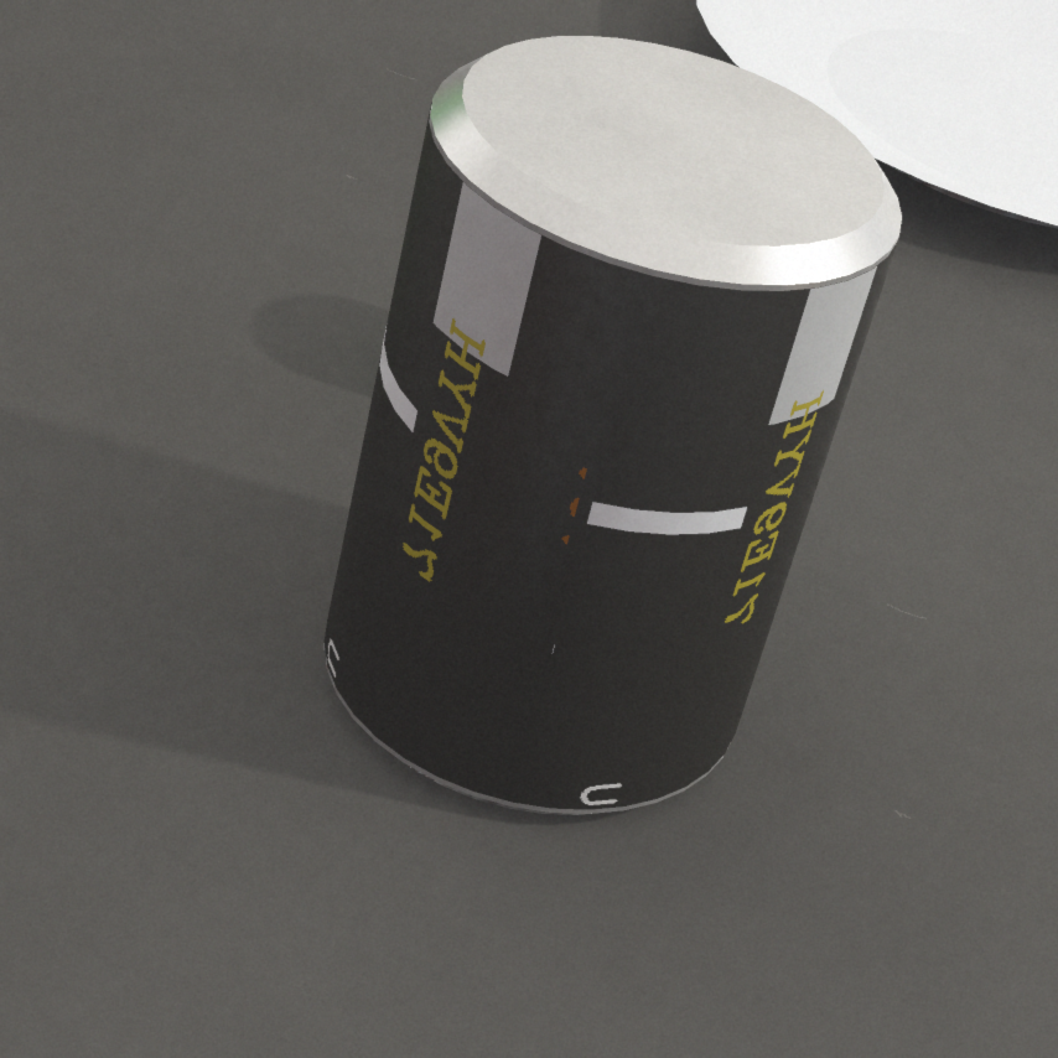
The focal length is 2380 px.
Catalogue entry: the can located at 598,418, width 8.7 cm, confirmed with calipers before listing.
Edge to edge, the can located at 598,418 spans 8.7 cm.
